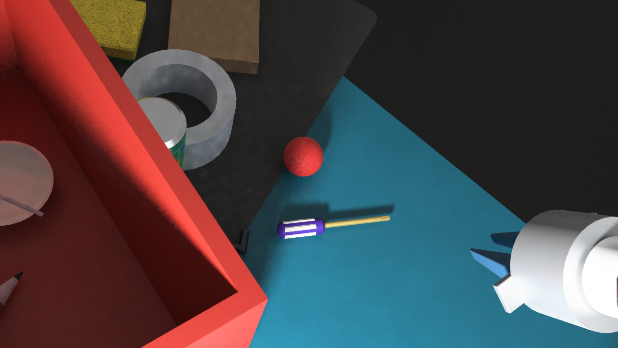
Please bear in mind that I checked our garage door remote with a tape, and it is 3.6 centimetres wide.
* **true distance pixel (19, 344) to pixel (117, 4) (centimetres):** 36.6
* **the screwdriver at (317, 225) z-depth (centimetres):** 72.3
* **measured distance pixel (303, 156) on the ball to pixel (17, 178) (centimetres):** 26.8
